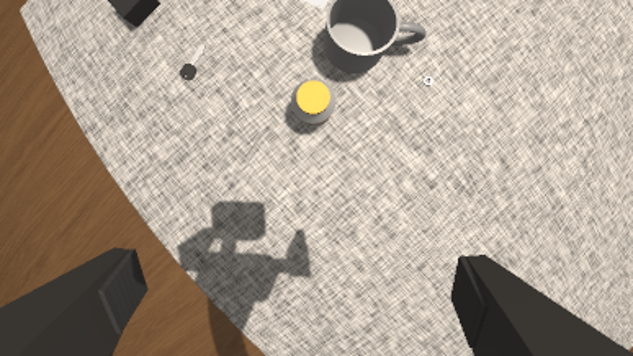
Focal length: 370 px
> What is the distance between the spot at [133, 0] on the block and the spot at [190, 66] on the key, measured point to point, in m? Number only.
0.108
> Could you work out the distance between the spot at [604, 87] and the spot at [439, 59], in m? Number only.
0.271
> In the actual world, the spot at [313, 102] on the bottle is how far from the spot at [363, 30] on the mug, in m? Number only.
0.141
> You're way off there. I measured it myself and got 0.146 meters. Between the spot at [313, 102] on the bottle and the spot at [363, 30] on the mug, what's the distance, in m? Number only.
0.146
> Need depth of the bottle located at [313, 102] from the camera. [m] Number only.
0.336
